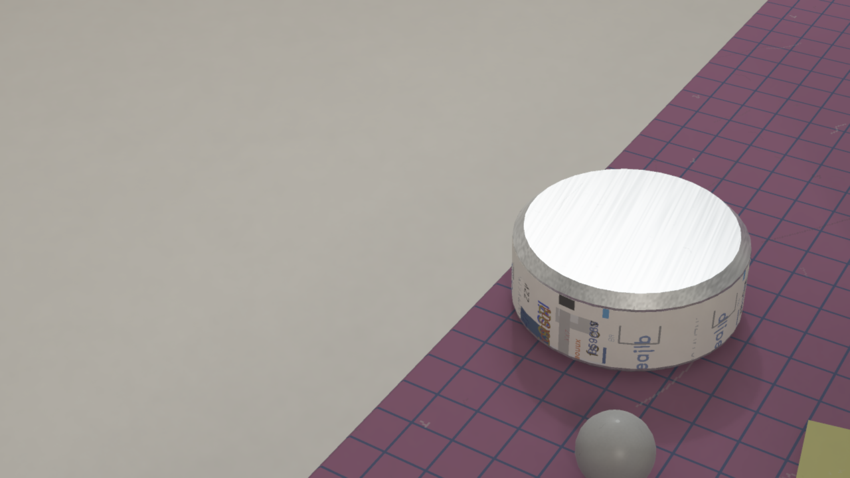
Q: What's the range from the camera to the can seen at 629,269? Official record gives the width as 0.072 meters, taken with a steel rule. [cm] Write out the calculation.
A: True size ≈ 7.2 cm (your figure)
Edges: (512, 268), (748, 272)
Apparent size = √((748 - 512)² + (272 - 268)²) = 236 px
Focal length ≈ 1240 px
Depth = focal length × true size / apparent size = 1240 × 7.2 / 236 = 37.8 cm
